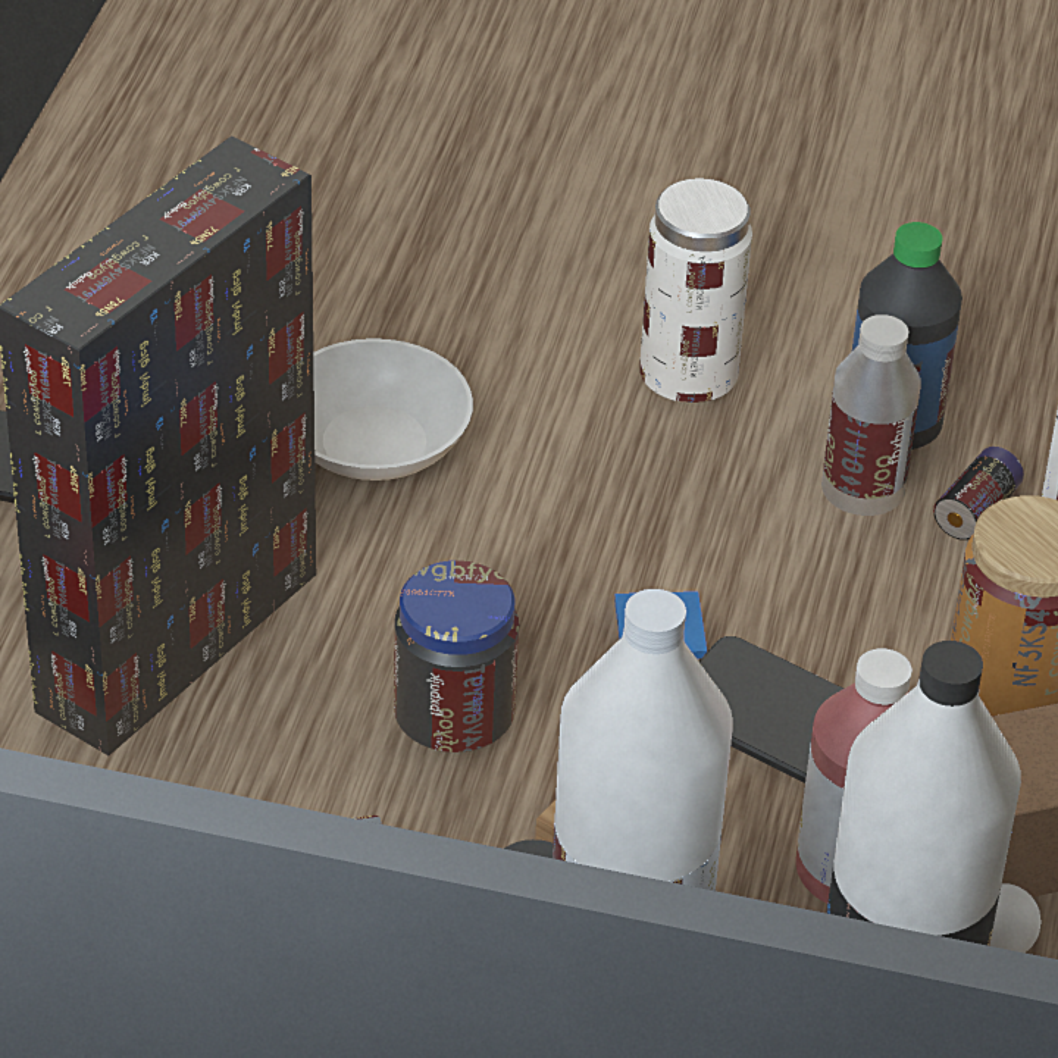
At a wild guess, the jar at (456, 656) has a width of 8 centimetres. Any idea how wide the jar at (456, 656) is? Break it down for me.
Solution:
Distance from the camera ≈ 201.9 cm
Endpoints: (394, 656), (516, 656)
Span in the image = 516 - 394 = 122 px
Focal length ≈ 3470 px
Actual span = distance from the camera × span in the image / focal length = 201.9 × 122 / 3470 = 7.1 cm
